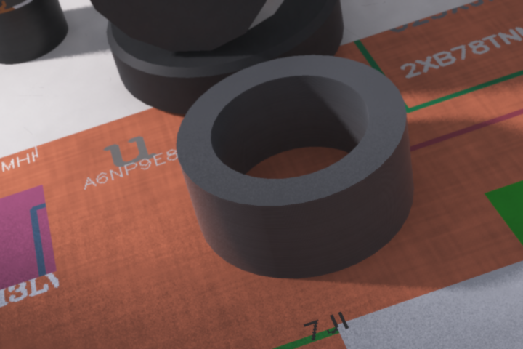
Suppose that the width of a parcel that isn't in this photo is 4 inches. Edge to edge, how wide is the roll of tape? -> 4.1 inches
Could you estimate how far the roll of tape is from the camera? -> 15.8 inches
